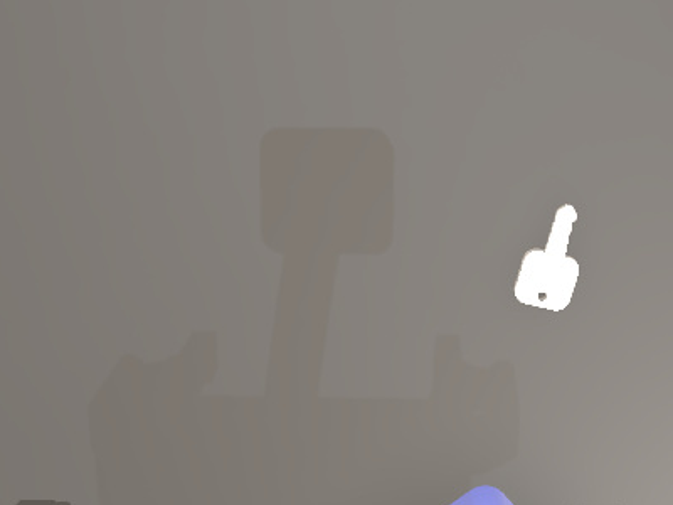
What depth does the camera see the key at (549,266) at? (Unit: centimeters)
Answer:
I'd say 35 cm.
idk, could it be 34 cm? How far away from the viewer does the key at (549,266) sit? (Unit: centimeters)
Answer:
Roughly 35 cm.
